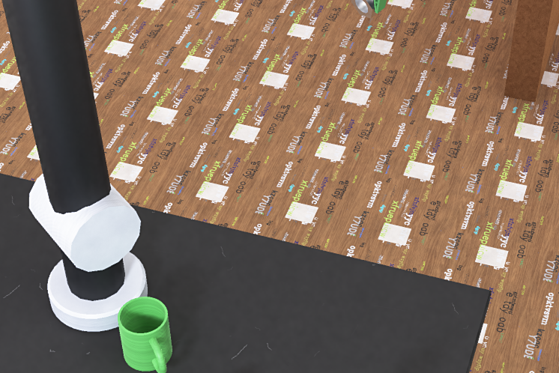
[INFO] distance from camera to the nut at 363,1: 1.6 meters.
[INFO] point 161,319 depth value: 1.6 meters.
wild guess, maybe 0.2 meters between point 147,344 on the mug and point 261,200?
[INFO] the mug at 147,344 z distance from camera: 1.5 meters.
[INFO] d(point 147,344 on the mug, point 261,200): 1.6 meters.
